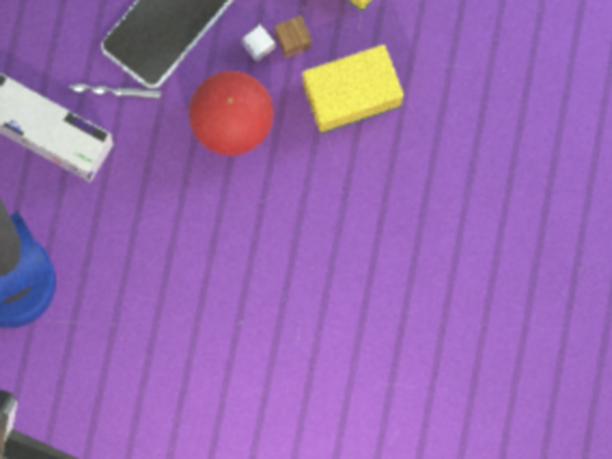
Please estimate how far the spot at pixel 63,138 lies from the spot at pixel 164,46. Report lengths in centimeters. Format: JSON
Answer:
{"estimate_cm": 15}
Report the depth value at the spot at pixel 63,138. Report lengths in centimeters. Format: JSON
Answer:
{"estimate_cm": 258}
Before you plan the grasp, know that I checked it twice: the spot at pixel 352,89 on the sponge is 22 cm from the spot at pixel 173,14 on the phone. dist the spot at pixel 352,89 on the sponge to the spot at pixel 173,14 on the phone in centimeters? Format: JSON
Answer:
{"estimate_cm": 22}
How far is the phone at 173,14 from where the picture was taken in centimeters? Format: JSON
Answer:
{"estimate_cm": 290}
